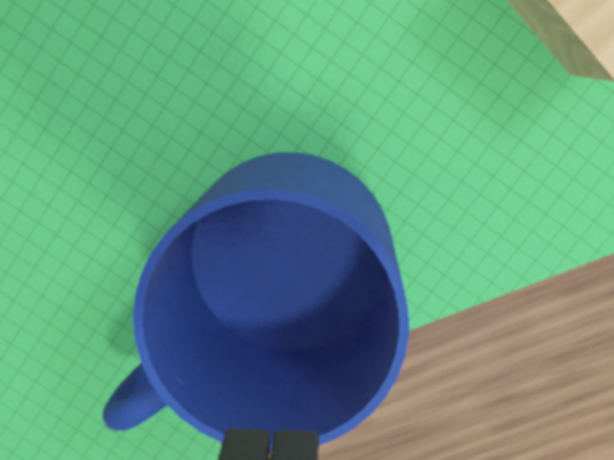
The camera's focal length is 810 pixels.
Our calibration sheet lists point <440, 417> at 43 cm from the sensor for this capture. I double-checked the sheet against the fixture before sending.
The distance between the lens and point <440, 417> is 43 cm.
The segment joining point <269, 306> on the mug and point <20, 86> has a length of 17 cm.
